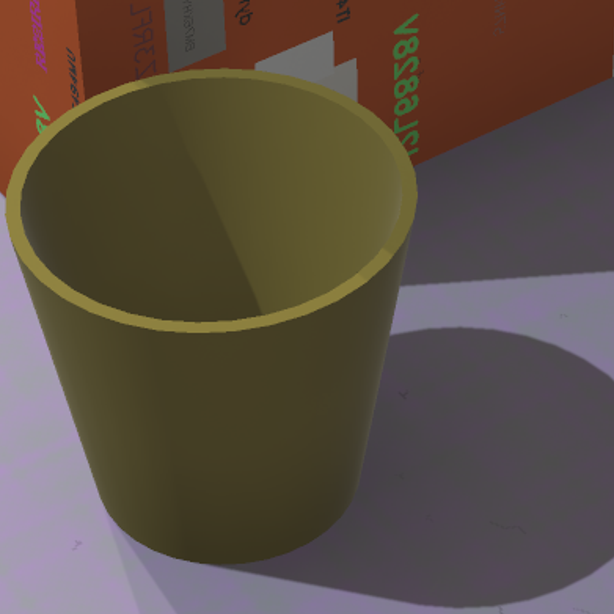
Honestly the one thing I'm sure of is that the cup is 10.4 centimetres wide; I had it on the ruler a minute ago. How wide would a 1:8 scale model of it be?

1.3 centimetres

